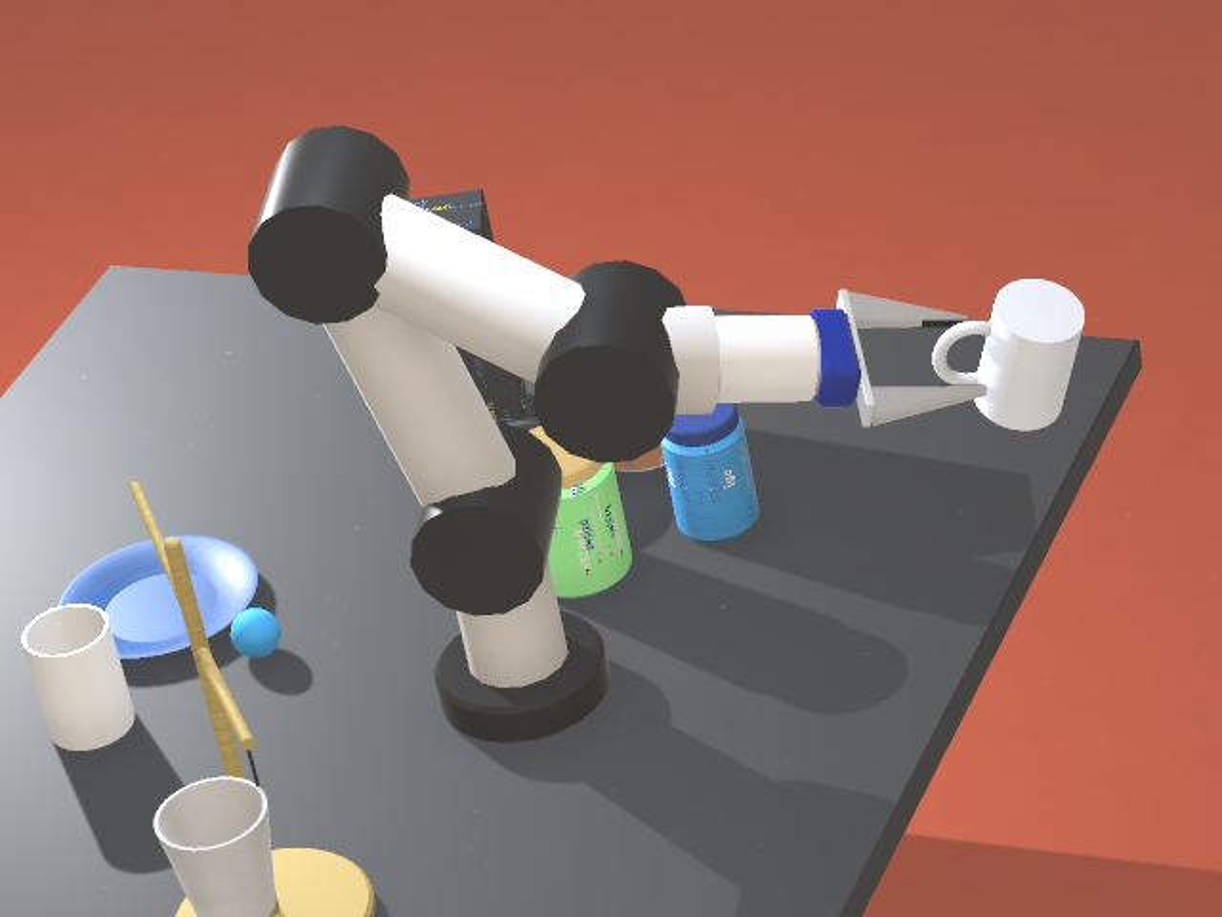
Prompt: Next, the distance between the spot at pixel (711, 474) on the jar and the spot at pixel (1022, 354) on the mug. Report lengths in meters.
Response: 0.42

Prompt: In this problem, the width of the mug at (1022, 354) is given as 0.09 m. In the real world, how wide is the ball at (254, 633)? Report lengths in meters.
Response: 0.04

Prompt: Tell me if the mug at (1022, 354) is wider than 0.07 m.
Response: yep

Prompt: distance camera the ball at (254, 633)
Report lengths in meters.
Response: 3.47

